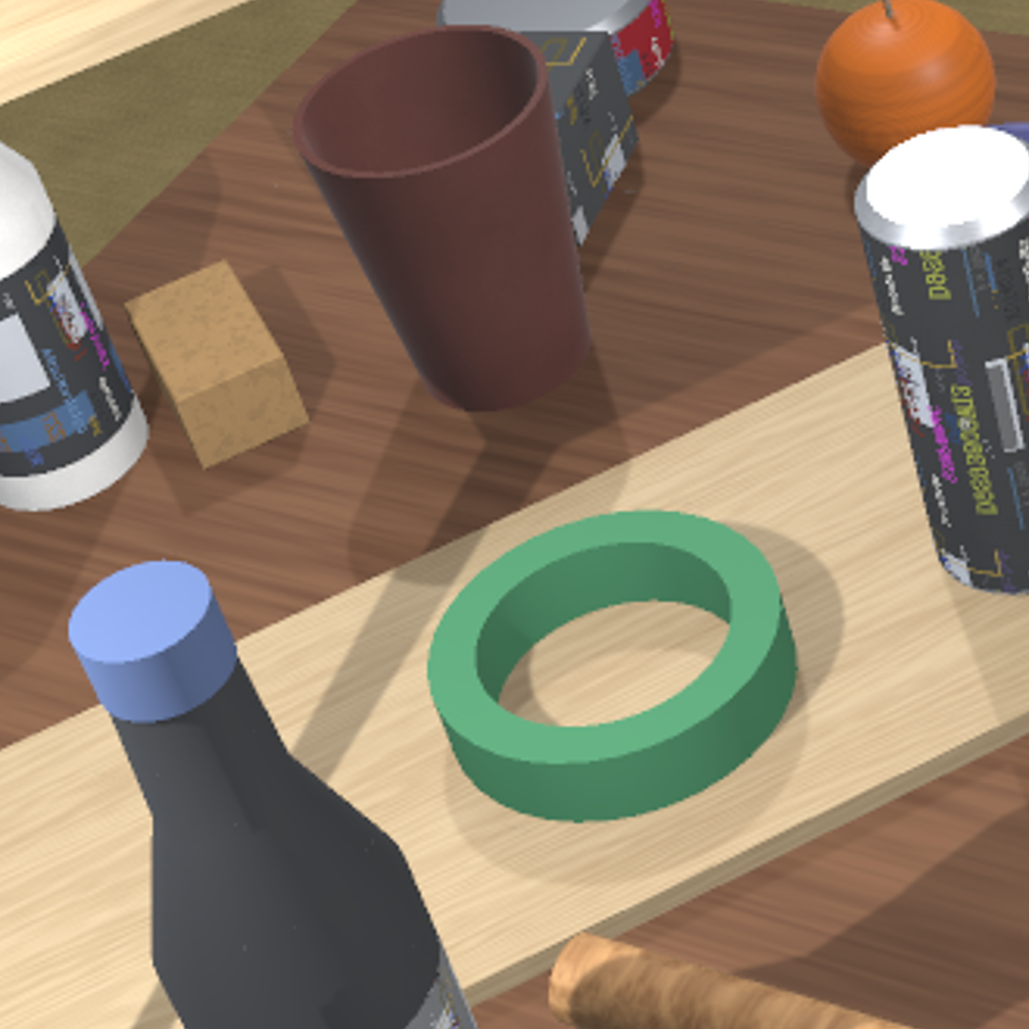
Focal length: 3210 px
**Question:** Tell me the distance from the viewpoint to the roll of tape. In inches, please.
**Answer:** 34.8 inches

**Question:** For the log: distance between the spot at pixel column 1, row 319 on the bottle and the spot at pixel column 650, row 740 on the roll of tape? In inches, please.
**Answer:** 11.2 inches

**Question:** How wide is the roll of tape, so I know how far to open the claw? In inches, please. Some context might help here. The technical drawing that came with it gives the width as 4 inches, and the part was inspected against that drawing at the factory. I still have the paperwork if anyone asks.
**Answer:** 4 inches

